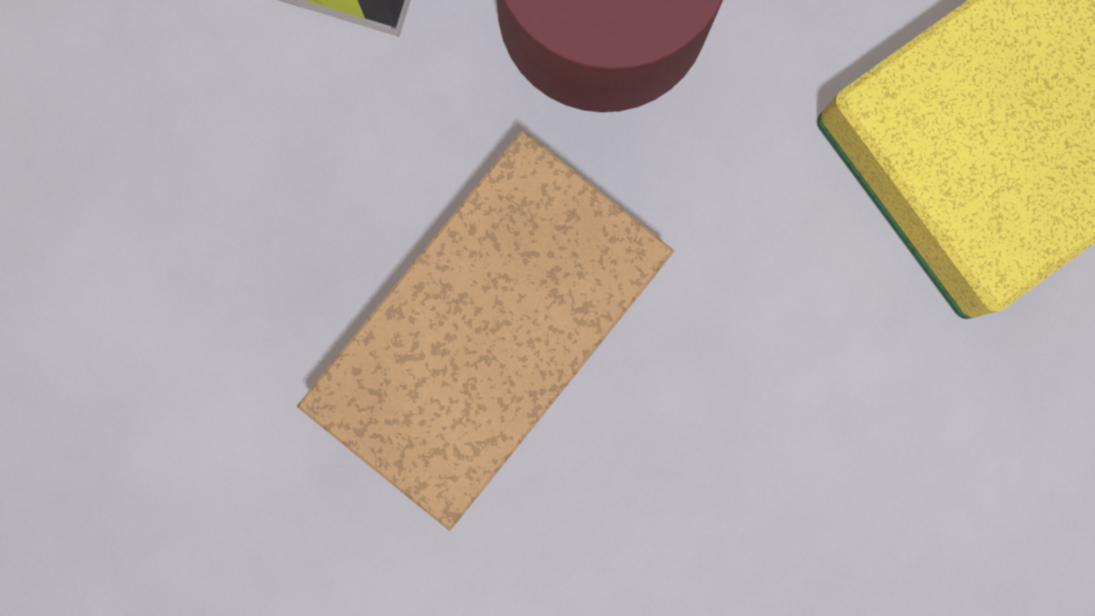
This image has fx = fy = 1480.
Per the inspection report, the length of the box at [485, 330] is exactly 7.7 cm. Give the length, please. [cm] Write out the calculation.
Actual size ≈ 7.7 cm, as given
Answer: 7.7 cm
